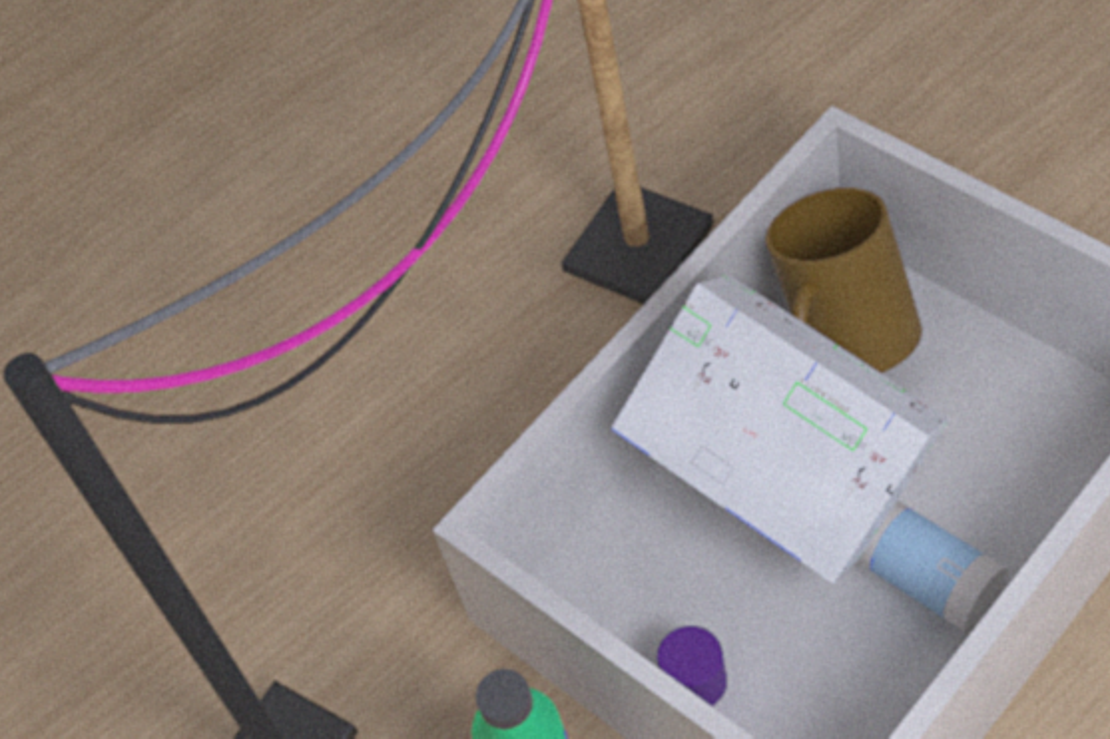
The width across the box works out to 16.5 centimeters.
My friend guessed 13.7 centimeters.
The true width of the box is 16.5 centimeters.
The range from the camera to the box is 114.8 centimeters.
